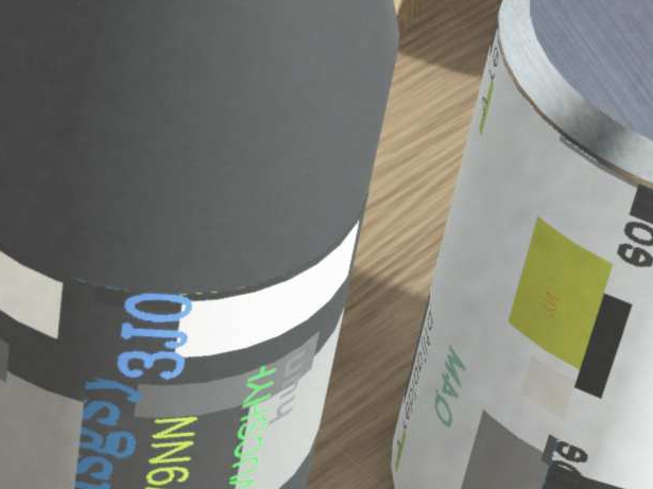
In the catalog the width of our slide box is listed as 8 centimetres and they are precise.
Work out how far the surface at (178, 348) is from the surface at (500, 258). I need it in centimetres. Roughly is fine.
8 centimetres
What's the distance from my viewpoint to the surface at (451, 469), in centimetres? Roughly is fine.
38 centimetres
